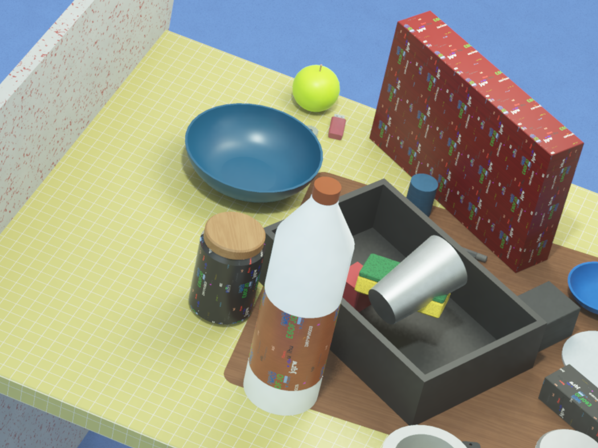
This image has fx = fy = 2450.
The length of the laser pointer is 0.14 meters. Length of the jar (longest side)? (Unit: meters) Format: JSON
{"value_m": 0.14}
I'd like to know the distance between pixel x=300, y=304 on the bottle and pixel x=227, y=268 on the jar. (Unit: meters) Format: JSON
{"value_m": 0.17}
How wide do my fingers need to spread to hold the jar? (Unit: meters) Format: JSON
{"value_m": 0.08}
